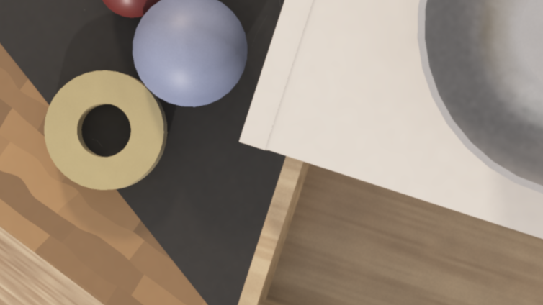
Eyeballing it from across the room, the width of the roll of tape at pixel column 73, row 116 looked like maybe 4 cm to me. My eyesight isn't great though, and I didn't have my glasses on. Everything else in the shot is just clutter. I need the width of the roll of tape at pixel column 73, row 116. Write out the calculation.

Distance from the camera ~ 153.9 cm
Opposite edges: (45, 130), (166, 130)
Span in the image = 166 - 45 = 121 px
Focal length ~ 2610 px
True span = distance from the camera * span in the image / focal length = 153.9 * 121 / 2610 = 7.1 cm
